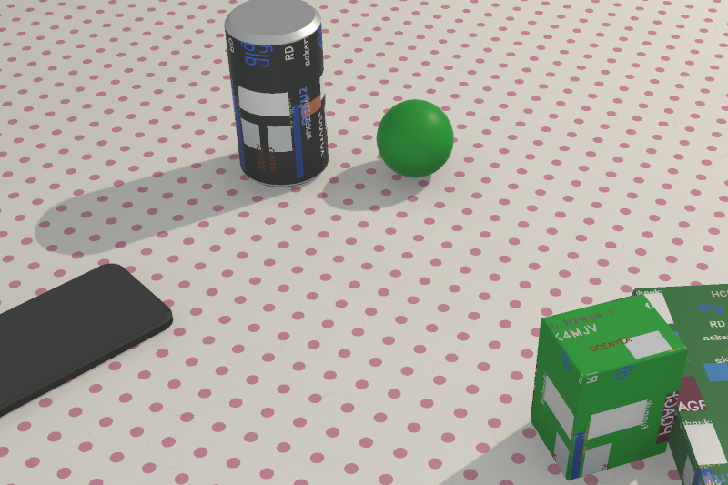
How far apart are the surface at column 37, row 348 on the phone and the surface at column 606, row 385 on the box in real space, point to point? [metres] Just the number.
0.344

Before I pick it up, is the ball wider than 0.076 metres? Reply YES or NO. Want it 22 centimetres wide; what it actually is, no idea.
NO

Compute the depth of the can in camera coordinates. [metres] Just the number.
0.777

